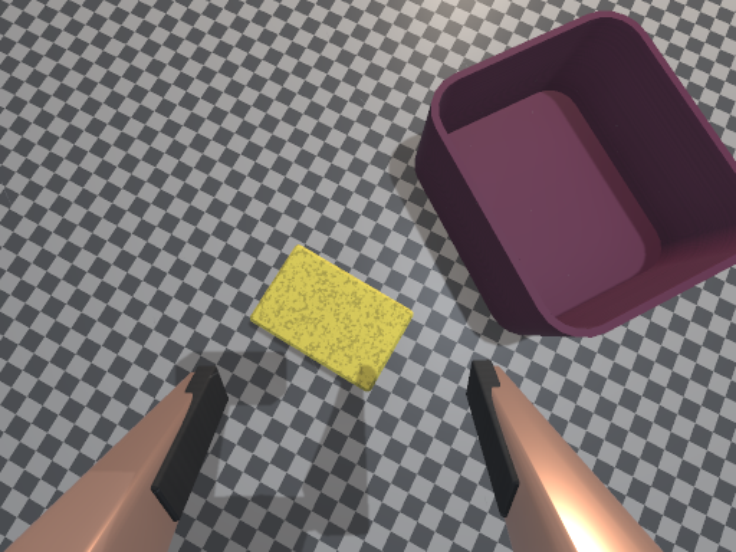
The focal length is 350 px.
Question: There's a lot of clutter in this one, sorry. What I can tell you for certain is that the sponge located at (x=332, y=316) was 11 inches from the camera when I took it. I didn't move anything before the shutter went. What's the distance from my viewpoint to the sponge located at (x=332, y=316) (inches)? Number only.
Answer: 11

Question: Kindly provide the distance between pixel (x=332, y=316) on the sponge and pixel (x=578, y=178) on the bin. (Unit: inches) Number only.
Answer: 10.8

